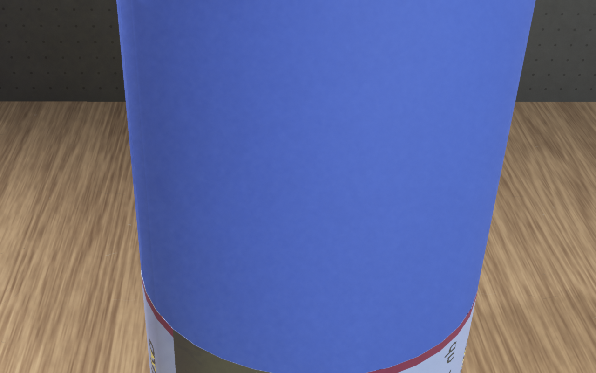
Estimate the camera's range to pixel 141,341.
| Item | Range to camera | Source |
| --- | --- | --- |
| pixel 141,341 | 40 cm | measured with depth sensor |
40 cm.
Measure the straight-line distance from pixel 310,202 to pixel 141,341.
27.3 cm
